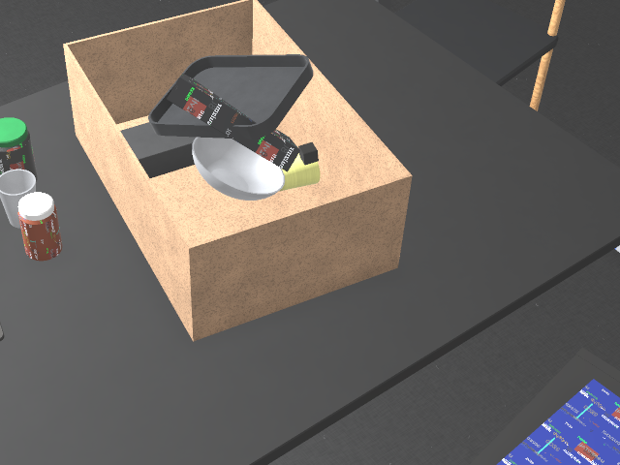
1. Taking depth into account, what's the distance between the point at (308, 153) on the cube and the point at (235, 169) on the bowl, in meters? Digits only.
0.14
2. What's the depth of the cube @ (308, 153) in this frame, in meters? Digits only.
1.95
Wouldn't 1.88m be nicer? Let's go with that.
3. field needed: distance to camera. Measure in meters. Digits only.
1.95
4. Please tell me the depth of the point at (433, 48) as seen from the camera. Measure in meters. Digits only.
2.39
